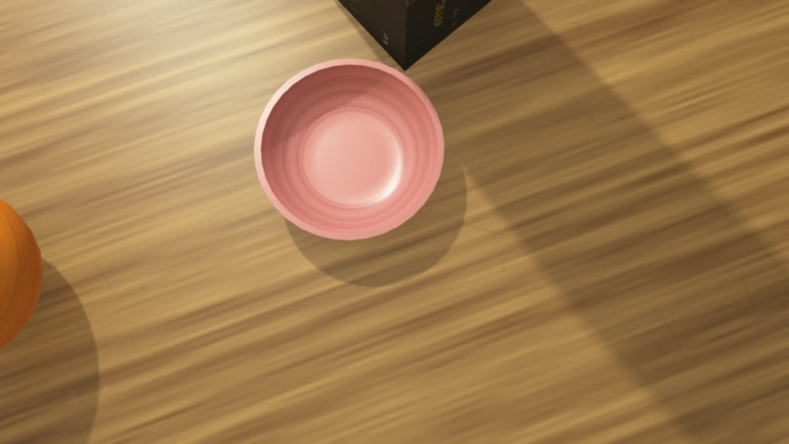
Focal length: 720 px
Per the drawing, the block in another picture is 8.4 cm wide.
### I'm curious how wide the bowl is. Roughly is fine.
9 cm.

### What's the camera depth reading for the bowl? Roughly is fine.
34 cm.

